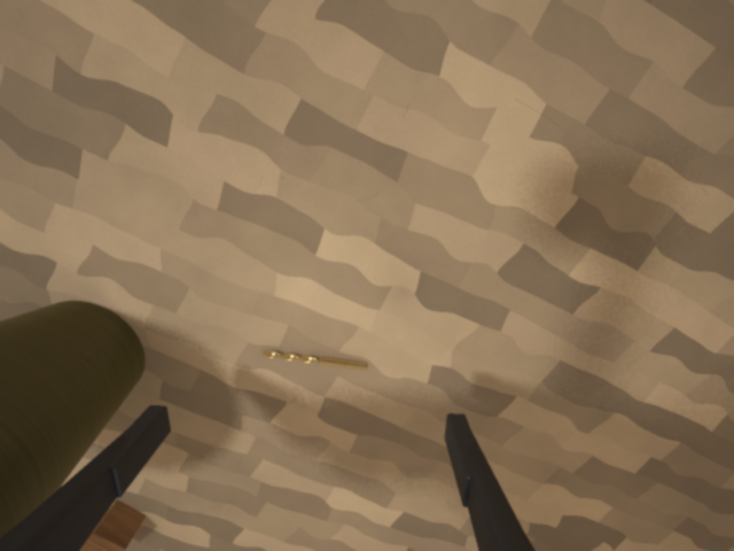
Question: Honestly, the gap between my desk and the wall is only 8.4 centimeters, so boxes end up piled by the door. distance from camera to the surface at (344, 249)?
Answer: That's 15.6 centimeters.

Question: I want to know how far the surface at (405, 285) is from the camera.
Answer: It's about 16.2 centimeters away.

